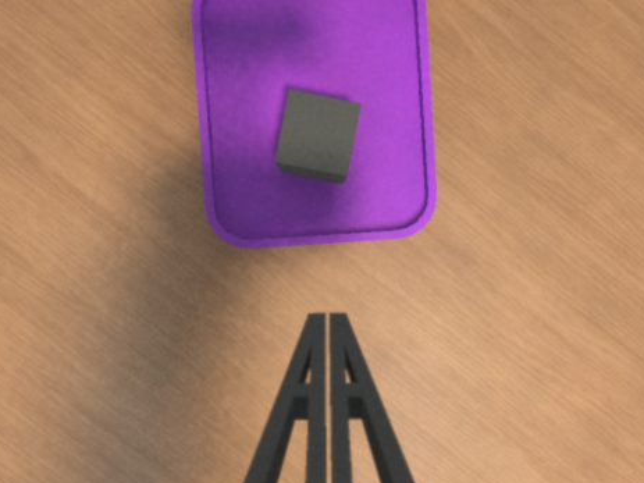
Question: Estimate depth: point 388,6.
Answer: It's 288 mm away.

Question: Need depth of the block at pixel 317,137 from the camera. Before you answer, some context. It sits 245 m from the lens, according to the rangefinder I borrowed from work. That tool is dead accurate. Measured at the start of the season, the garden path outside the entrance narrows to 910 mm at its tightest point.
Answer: Roughly 245 mm. The 245 m figure must have the wrong number or unit.

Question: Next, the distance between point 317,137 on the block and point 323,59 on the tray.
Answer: 81 mm or so.

